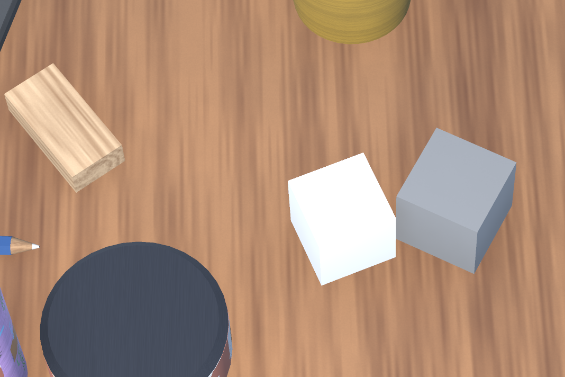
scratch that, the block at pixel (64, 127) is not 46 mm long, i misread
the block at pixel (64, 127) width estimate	31 mm
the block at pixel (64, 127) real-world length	62 mm
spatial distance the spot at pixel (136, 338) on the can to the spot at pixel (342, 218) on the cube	109 mm
